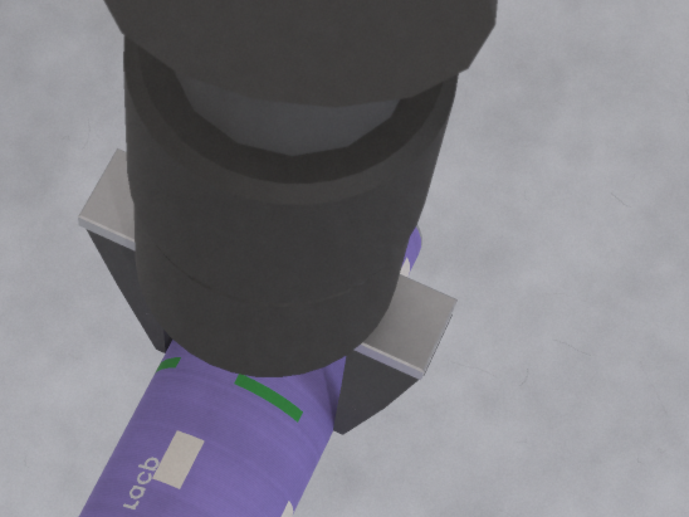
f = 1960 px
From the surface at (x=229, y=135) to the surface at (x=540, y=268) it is 55.5 cm.
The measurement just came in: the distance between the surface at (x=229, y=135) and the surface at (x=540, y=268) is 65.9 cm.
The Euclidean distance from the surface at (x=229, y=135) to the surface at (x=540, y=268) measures 65.9 cm.
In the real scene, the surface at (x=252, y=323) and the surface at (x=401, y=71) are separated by 14.7 cm, point to point.
